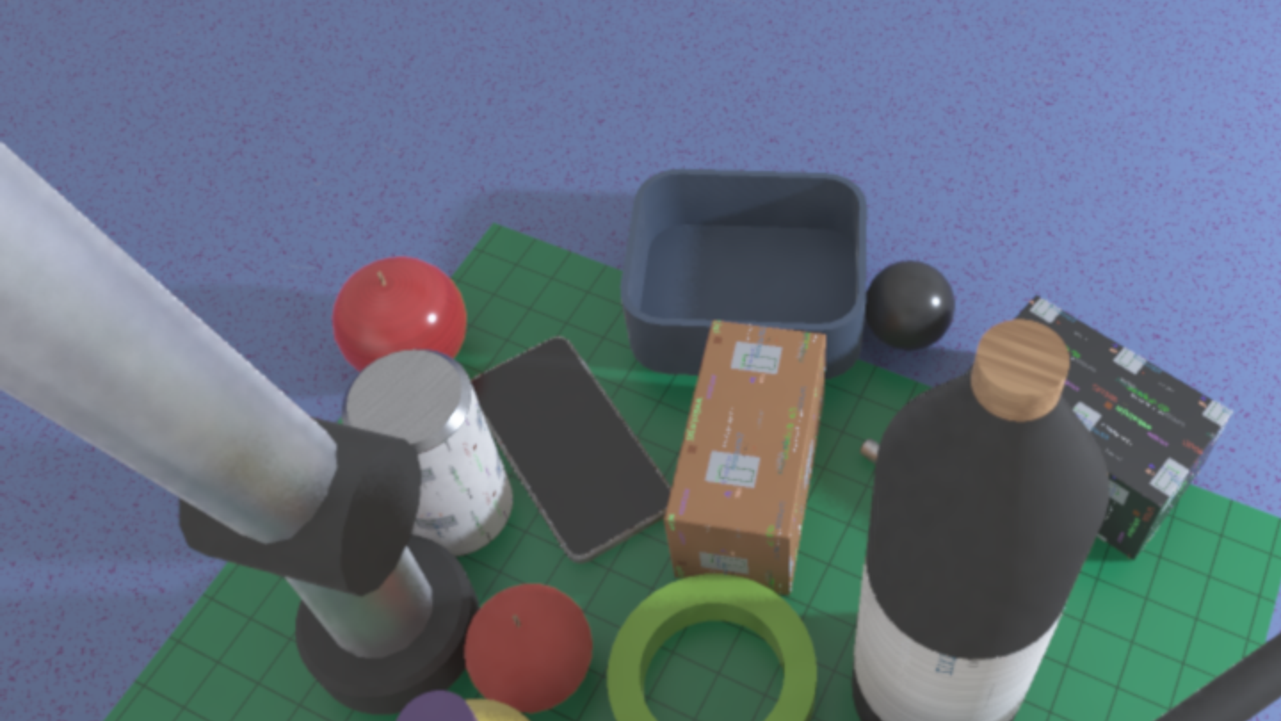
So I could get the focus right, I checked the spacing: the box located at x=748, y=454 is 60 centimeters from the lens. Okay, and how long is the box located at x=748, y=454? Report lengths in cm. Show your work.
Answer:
Distance from the camera = 60.0 cm (from the question)
Opposite edges: (724, 573), (766, 327)
Apparent span = √((766 - 724)² + (573 - 327)²) = 250 px
Focal length ≈ 1240 px
True span = distance from the camera · apparent span / focal length = 60.0 · 250 / 1240 = 12.1 cm
